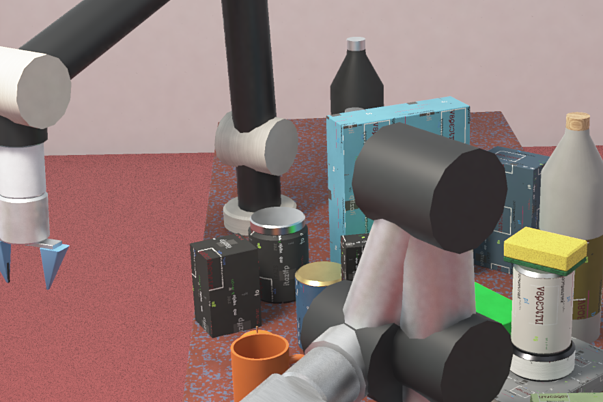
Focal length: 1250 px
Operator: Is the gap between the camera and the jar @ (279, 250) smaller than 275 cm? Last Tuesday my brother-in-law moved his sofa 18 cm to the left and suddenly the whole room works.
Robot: Yes.
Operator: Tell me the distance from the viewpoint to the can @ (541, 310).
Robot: 151 cm.
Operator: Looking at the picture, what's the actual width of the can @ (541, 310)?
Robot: 7 cm.
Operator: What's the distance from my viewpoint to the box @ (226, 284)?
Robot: 171 cm.
